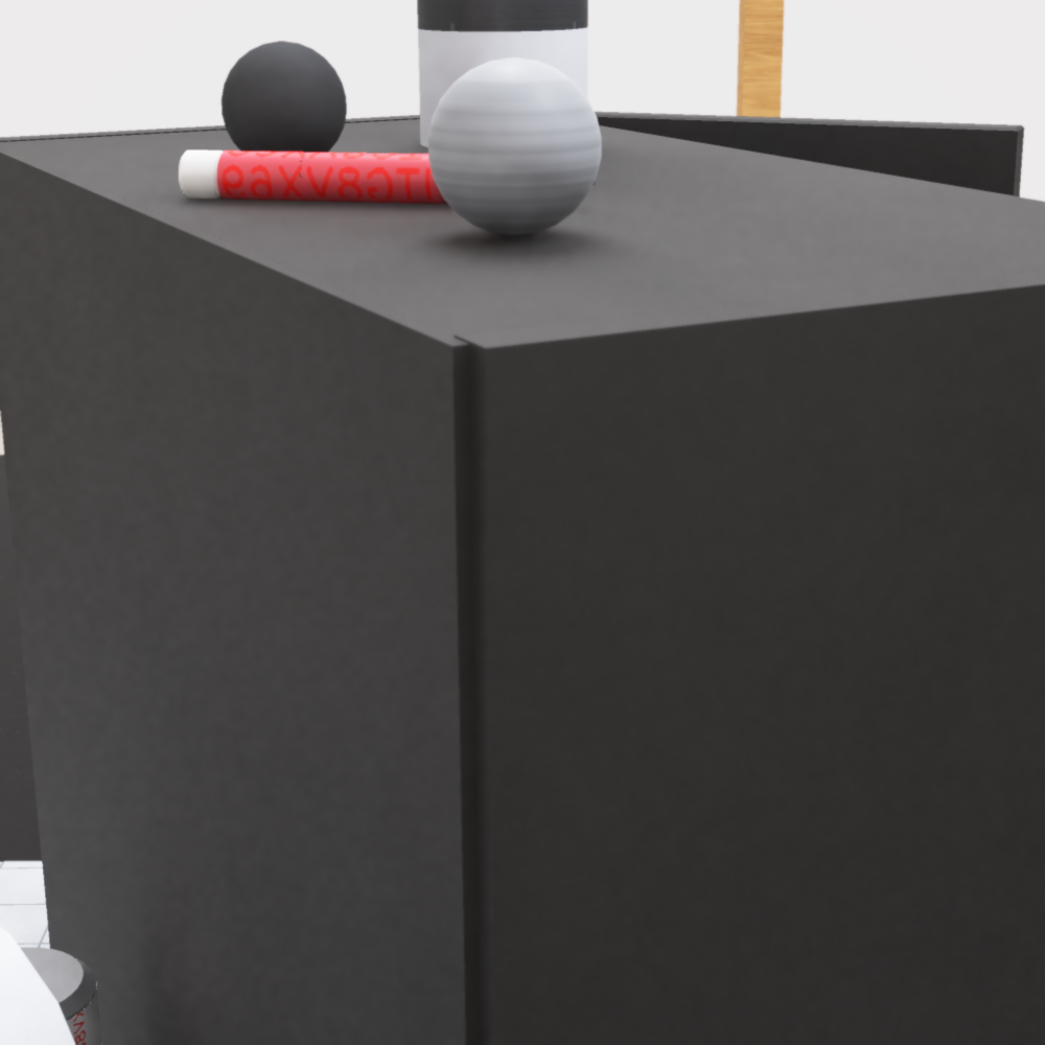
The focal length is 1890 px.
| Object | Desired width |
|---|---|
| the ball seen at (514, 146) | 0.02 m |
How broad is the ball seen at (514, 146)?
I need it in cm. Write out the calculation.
Distance from the camera ≈ 45.8 cm
Endpoints: (428, 146), (600, 146)
Size in the image = 600 − 428 = 172 px
Physical size = distance from the camera × size in the image ÷ focal length = 45.8 × 172 ÷ 1890 = 4.2 cm
